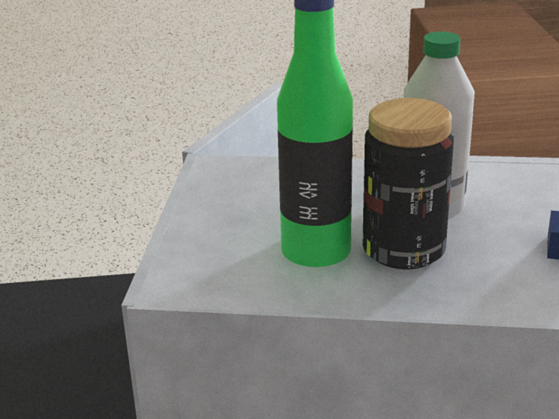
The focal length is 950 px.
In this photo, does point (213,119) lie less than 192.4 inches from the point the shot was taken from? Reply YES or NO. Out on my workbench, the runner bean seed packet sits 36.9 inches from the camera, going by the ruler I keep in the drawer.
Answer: YES
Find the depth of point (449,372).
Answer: 29.1 inches
